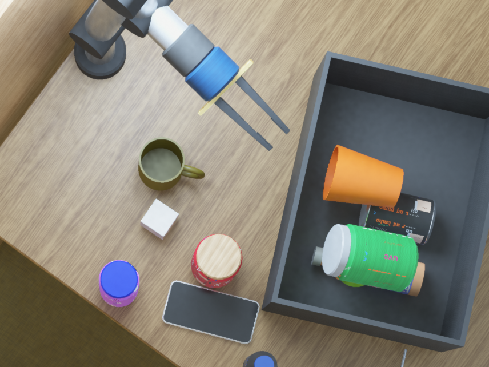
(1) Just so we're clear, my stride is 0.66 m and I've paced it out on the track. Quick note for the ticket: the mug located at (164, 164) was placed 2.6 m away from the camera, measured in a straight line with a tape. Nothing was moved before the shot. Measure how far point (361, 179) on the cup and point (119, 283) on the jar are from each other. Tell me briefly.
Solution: Between point (361, 179) on the cup and point (119, 283) on the jar, the distance is 0.41 m.
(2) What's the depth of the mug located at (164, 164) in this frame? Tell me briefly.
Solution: The depth of the mug located at (164, 164) is 2.6 m.
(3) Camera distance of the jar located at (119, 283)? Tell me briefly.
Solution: The jar located at (119, 283) is at a depth of 2.43 m.
